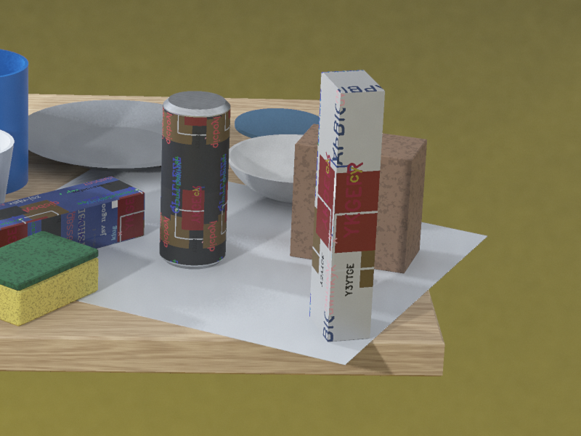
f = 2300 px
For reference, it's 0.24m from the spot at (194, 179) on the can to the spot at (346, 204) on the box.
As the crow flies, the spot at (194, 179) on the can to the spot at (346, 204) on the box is 0.24m.
